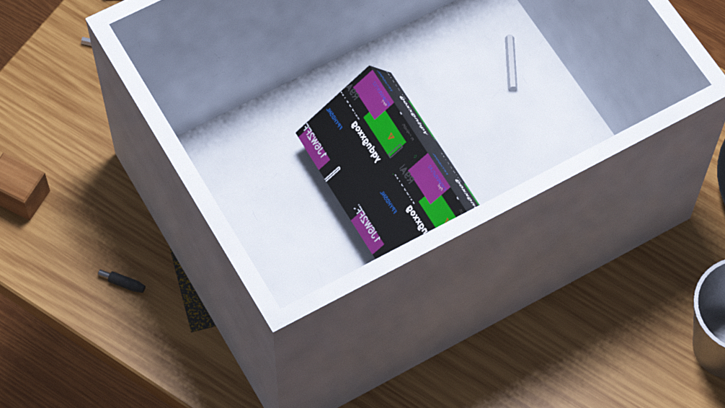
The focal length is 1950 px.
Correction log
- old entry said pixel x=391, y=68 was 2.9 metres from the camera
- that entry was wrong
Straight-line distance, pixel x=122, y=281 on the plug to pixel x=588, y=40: 0.4 metres.
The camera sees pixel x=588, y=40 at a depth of 1.7 metres.
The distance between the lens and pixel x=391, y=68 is 1.7 metres.
